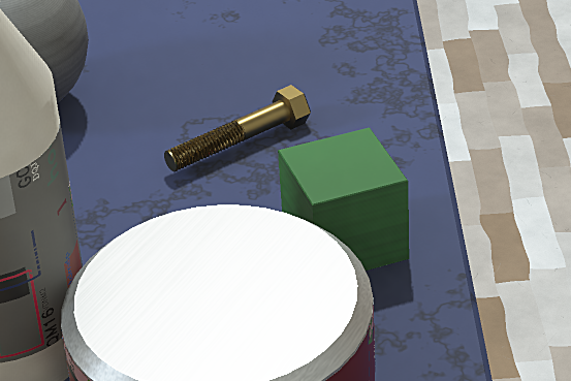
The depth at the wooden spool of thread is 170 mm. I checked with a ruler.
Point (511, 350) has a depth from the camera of 1632 mm.
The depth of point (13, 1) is 543 mm.
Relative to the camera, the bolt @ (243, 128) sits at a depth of 552 mm.
